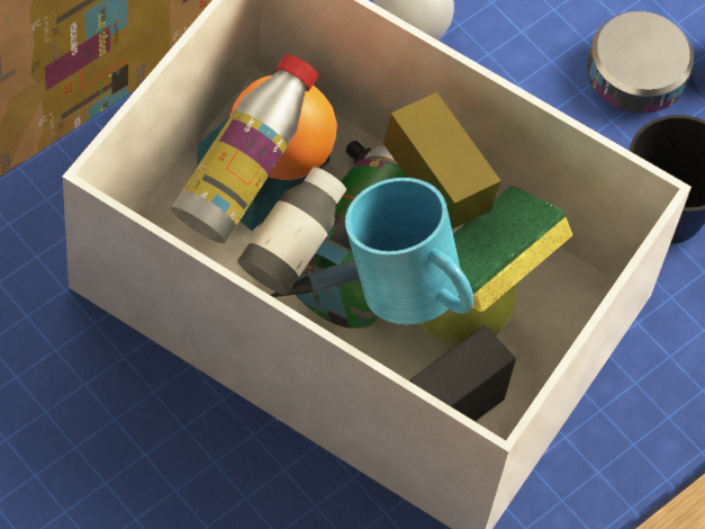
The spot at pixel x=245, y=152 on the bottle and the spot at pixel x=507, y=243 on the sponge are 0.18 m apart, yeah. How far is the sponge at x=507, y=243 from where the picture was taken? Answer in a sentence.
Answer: The distance from the camera to the sponge at x=507, y=243 is 1.62 m.
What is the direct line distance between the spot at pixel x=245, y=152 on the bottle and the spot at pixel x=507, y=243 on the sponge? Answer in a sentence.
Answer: The vector from the spot at pixel x=245, y=152 on the bottle to the spot at pixel x=507, y=243 on the sponge has a length of 0.18 m.
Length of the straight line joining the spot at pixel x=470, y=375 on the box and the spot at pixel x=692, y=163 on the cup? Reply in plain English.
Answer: Straight-line distance, the spot at pixel x=470, y=375 on the box to the spot at pixel x=692, y=163 on the cup: 0.26 m.
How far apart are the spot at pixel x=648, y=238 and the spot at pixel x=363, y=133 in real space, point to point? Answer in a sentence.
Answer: Measured in 3D, the distance from the spot at pixel x=648, y=238 to the spot at pixel x=363, y=133 is 0.28 m.
